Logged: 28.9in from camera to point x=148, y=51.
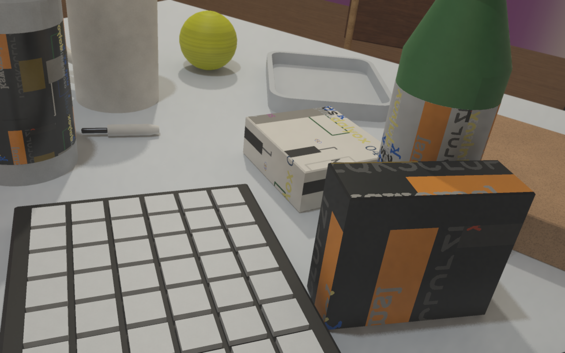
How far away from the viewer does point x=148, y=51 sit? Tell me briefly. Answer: The answer is 28.9in.
